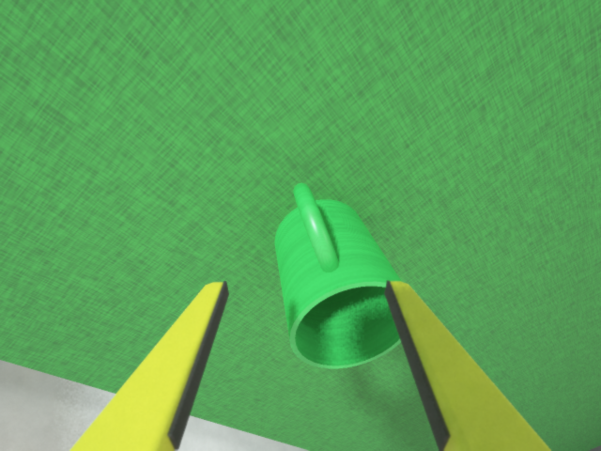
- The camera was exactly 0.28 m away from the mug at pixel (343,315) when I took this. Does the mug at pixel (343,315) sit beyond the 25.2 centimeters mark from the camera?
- yes
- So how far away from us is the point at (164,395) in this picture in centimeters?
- 7.6 centimeters
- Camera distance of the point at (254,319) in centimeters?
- 36.3 centimeters
